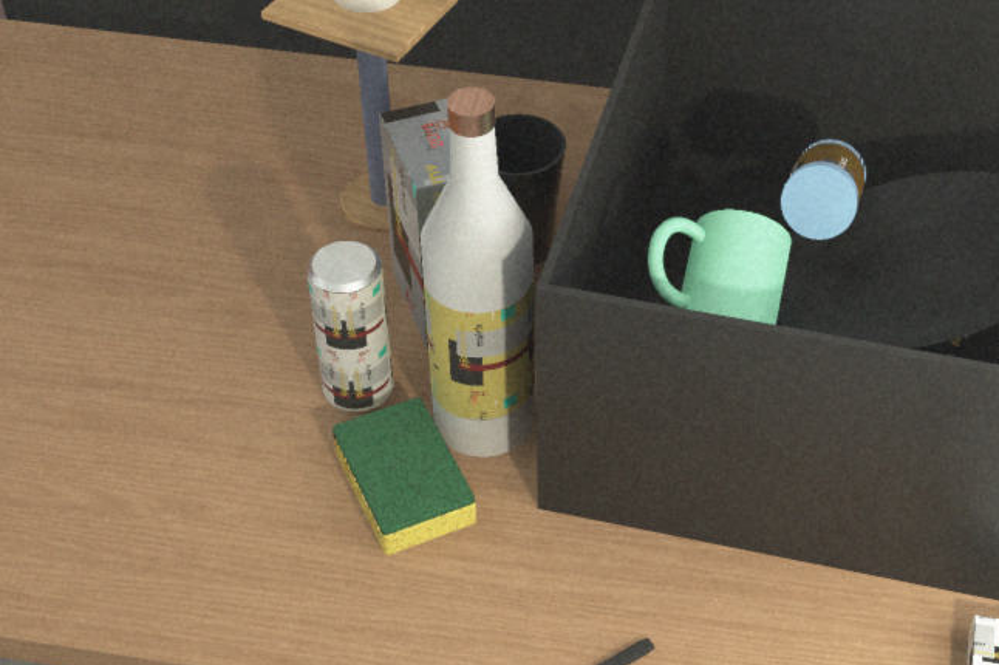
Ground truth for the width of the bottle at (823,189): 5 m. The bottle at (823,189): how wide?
I think there's been a mix-up: it looks like 5 centimeters, not 5 m.
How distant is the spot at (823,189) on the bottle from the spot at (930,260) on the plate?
10 centimeters.
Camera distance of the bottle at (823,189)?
119 centimeters.
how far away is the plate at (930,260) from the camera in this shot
123 centimeters.
